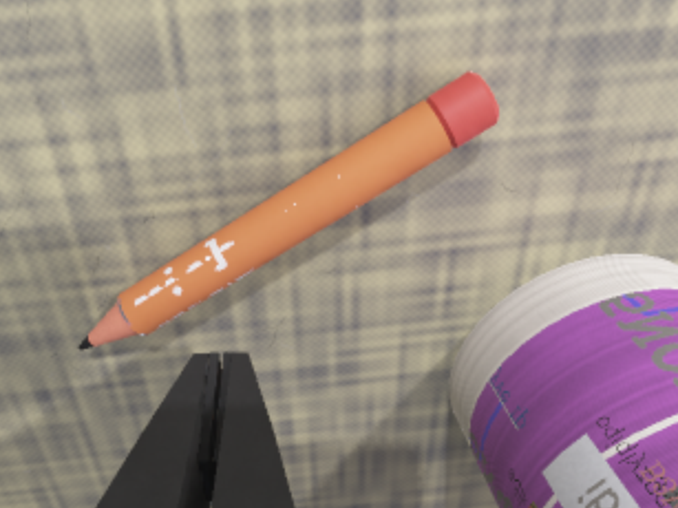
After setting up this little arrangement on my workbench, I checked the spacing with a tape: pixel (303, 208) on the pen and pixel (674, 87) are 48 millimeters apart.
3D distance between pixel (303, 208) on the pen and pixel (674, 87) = 48 millimeters
